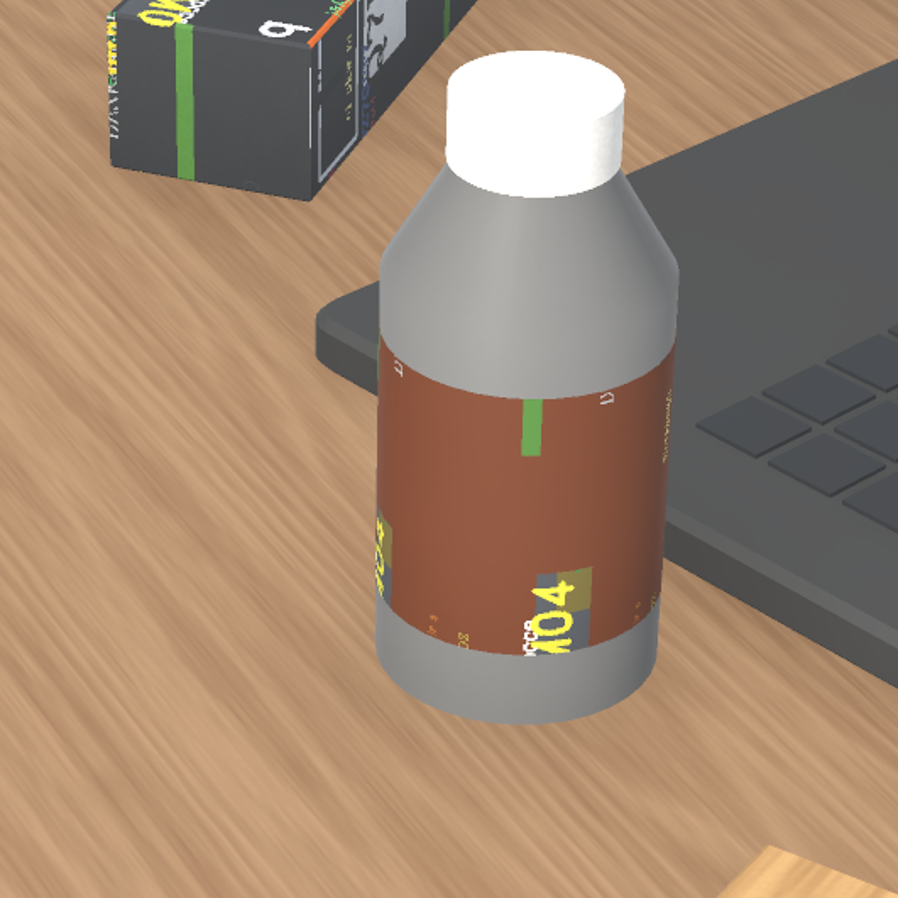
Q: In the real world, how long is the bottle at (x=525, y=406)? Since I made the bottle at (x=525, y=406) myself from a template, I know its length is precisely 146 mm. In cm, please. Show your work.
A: True size ≈ 14.6 cm (from the question)
Answer: 14.6 cm
